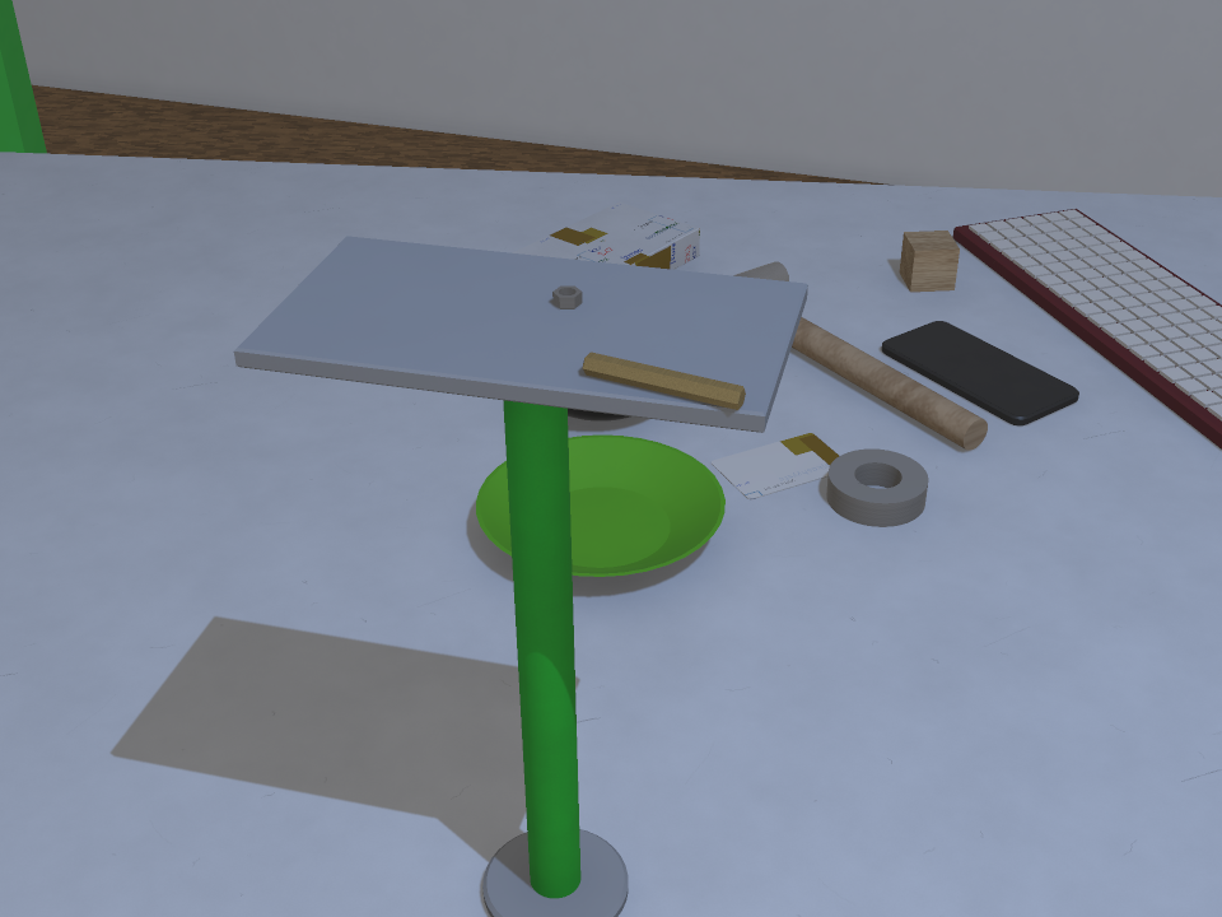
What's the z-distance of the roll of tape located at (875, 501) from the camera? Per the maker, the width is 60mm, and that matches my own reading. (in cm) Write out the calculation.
Real size ≈ 6.0 cm, as given
Edge pixels: (828, 483), (926, 492)
Apparent size = √((926 − 828)² + (492 − 483)²) = 98 px
Focal length ≈ 1460 px
Distance from the camera = focal length × real size / apparent size = 1460 × 6.0 / 98 = 89.4 cm
